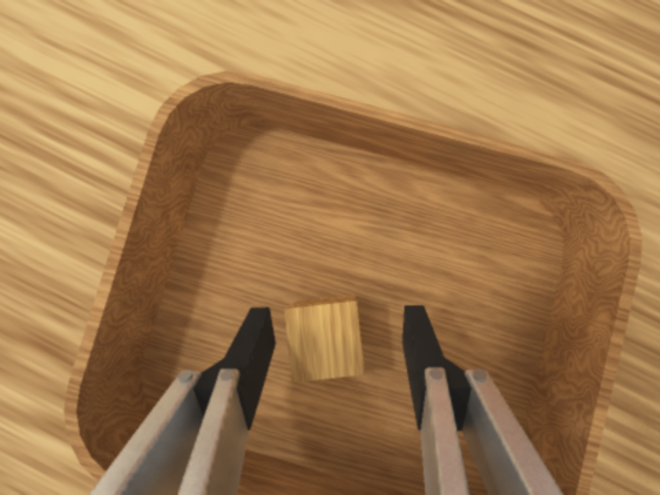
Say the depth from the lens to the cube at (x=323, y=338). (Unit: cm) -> ~15.4 cm
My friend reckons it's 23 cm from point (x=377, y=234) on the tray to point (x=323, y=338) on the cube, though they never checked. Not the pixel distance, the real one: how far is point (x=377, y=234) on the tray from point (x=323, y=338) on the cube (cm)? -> ~6.8 cm
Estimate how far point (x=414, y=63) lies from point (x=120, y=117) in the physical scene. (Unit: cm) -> ~18 cm
